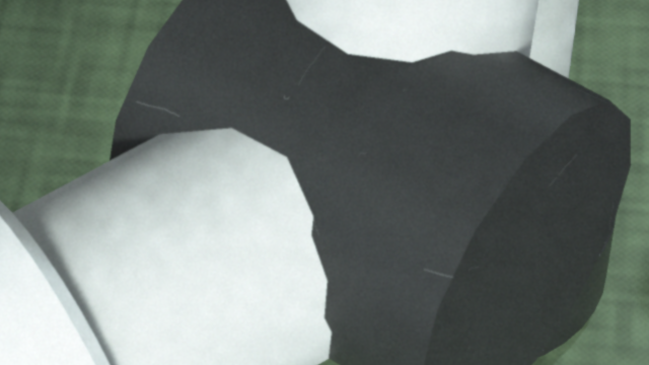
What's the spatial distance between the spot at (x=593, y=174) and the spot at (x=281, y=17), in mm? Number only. 66
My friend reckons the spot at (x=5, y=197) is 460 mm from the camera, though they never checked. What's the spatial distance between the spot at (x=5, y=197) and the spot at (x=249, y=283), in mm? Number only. 351
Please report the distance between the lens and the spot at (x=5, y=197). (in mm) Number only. 814
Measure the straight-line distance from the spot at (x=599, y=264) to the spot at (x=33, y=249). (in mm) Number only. 336
